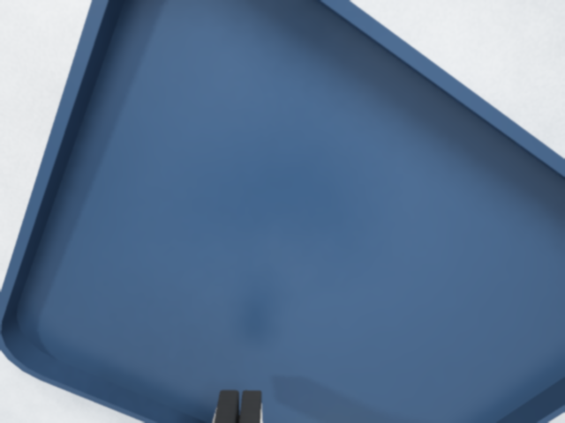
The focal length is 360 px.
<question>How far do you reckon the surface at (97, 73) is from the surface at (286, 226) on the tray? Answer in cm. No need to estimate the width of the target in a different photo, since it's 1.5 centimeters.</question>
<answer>6.4 centimeters</answer>
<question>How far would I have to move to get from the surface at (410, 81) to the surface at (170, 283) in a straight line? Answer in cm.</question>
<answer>9.4 centimeters</answer>
